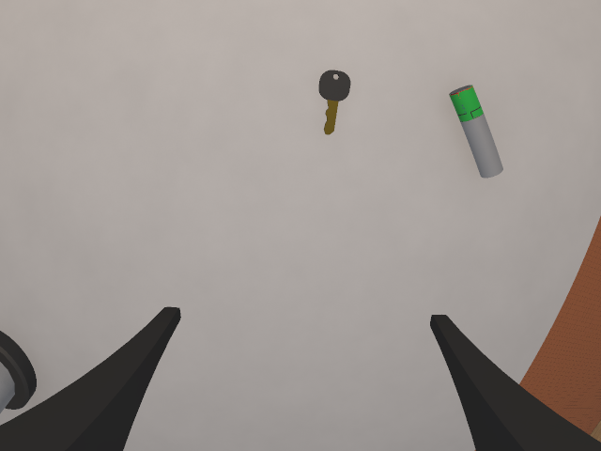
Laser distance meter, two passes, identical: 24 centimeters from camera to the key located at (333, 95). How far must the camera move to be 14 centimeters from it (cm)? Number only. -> 10
